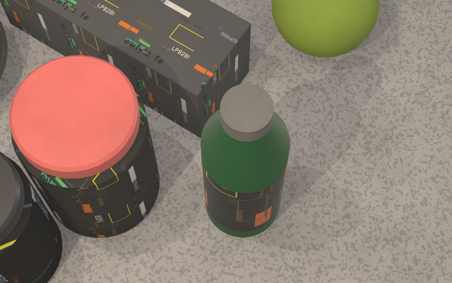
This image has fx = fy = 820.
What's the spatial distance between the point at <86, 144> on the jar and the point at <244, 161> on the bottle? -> Around 9.3 cm
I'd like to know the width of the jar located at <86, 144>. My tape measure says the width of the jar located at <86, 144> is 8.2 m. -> Roughly 8.2 cm. The 8.2 m figure must have the wrong number or unit.
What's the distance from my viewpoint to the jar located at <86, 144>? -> Around 47.7 cm
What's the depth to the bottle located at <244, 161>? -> Around 47.5 cm
